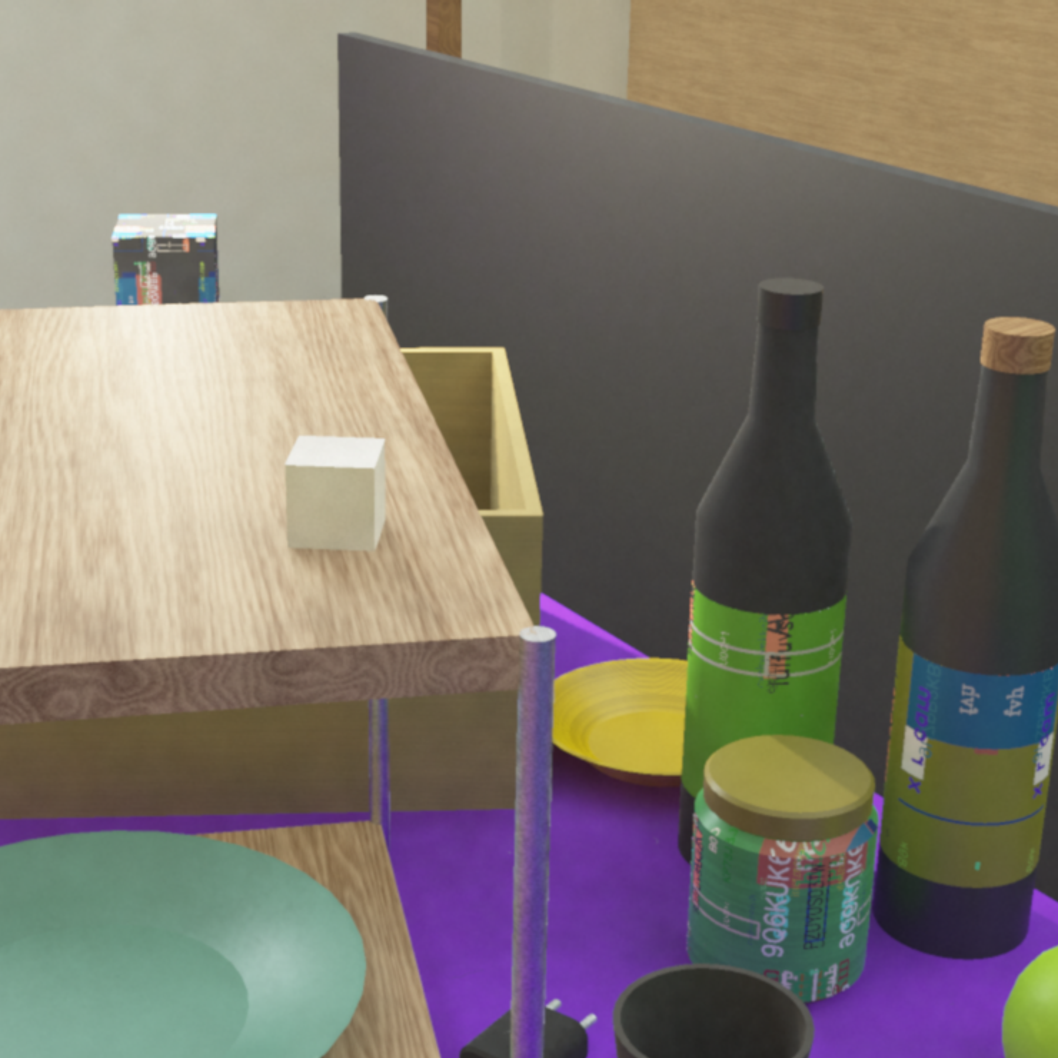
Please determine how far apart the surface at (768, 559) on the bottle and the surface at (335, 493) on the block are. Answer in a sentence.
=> A straight line from the surface at (768, 559) on the bottle to the surface at (335, 493) on the block would be 36 cm long.
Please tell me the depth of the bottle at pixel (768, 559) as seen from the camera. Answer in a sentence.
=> Along the camera's viewing axis, the bottle at pixel (768, 559) is 93 cm out.
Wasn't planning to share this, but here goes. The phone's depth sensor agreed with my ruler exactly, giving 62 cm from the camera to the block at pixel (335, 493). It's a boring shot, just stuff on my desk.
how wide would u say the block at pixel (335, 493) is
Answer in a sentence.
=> Edge to edge, the block at pixel (335, 493) spans 3 cm.
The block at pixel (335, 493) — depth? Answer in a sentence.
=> The camera sees the block at pixel (335, 493) at a depth of 62 cm.
